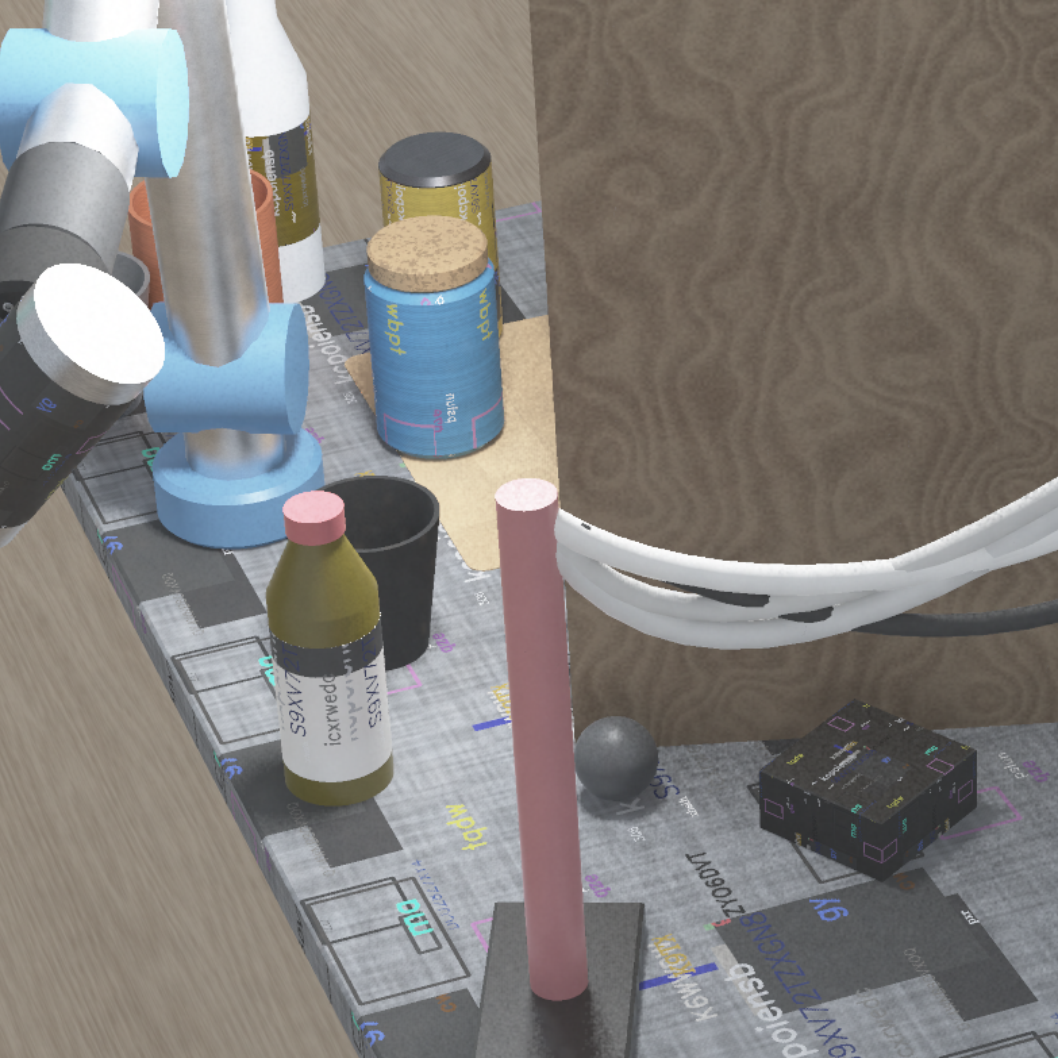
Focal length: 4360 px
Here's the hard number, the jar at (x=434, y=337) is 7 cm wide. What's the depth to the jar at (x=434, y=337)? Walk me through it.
Real size ≈ 7.0 cm (from the question)
Opposite edges: (369, 342), (497, 332)
Apparent size = √((497 - 369)² + (342 - 332)²) = 128 px
Distance = focal length × real size / apparent size = 4360 × 7.0 / 128 = 238.4 cm
